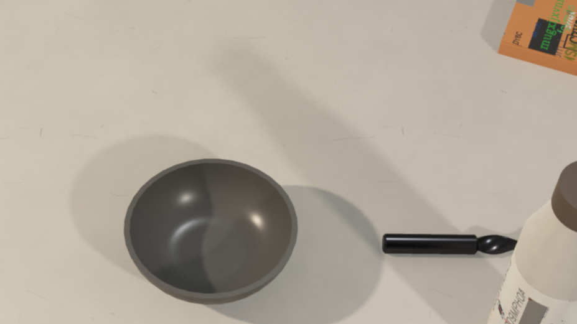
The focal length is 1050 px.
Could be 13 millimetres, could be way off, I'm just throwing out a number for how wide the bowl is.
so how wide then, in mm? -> 89
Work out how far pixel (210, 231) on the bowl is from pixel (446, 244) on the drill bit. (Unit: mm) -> 127
